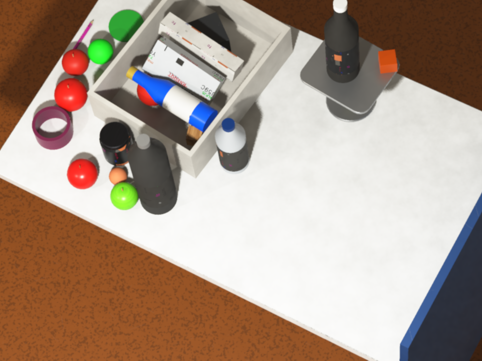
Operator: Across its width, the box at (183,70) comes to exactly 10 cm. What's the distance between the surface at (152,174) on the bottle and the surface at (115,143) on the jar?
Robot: 26 cm
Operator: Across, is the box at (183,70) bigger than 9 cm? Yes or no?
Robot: yes
